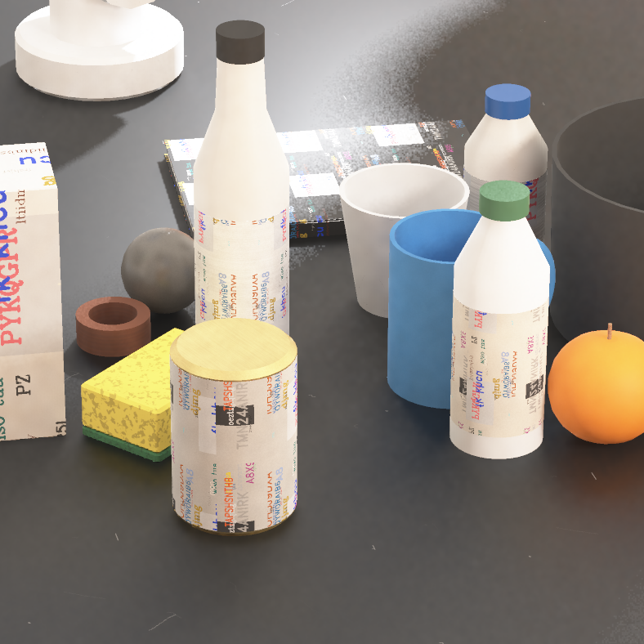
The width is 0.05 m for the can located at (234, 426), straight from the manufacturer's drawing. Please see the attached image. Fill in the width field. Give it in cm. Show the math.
True size = 5.0 cm (given)
Answer: 5.0 cm
